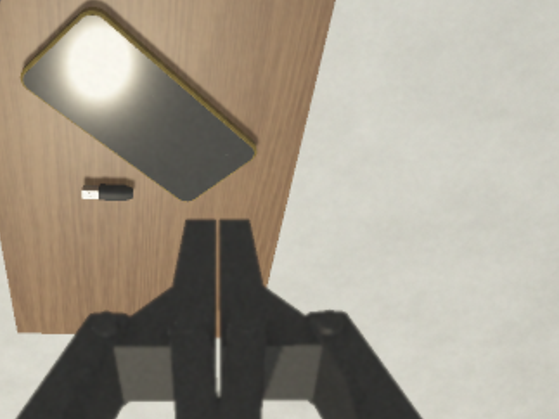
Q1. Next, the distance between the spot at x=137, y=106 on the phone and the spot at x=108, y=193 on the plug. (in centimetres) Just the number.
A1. 8

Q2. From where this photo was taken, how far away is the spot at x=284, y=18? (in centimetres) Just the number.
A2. 36.8

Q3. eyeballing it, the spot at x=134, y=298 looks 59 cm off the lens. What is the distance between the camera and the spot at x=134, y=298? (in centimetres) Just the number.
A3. 54.5

